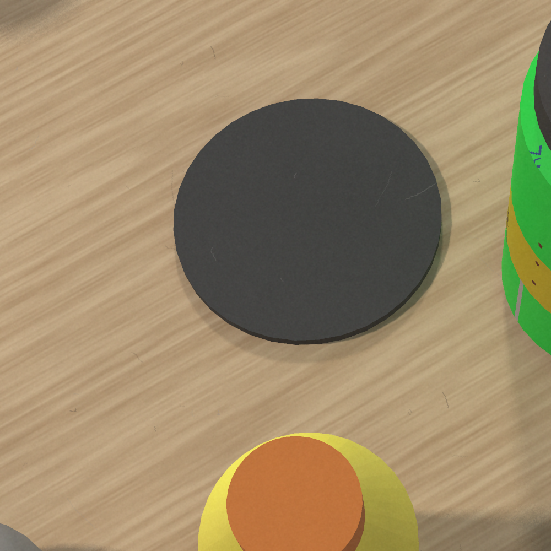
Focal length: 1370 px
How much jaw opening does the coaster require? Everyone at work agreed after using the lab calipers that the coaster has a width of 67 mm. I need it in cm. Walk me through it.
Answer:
Real size = 6.7 cm (your figure)
So the width is 6.7 cm.
